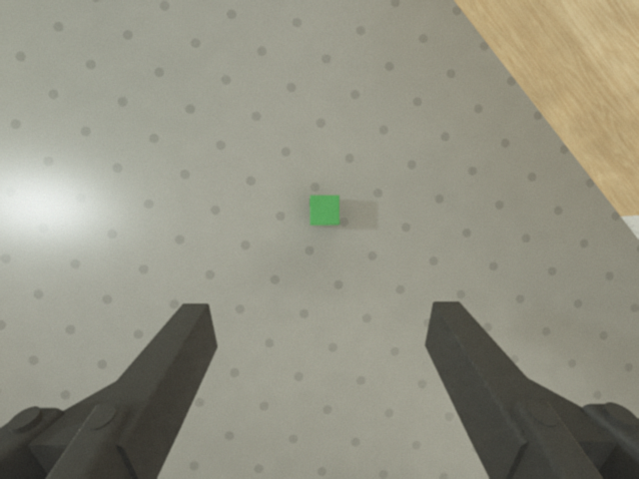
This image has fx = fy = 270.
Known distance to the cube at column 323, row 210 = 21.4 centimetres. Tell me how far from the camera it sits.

21.4 centimetres from the camera.

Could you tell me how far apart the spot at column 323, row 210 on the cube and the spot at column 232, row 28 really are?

Straight line: 17.7 centimetres.

